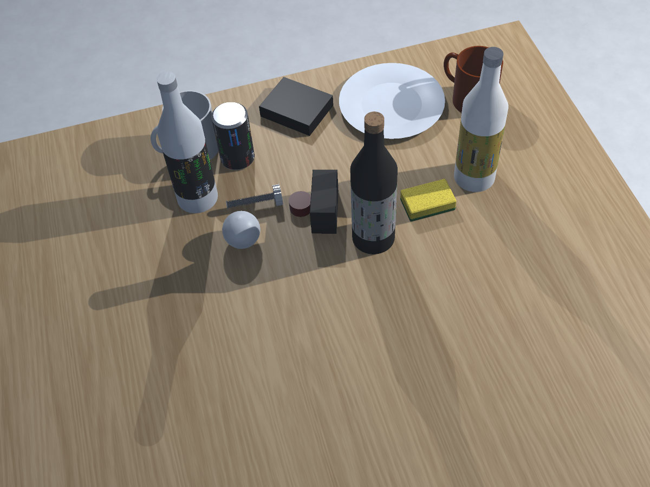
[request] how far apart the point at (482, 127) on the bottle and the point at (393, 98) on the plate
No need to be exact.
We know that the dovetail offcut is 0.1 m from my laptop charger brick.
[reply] ~0.3 m
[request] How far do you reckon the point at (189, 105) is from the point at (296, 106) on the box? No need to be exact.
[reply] ~0.2 m
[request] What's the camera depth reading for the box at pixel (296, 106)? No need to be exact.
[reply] ~1.7 m
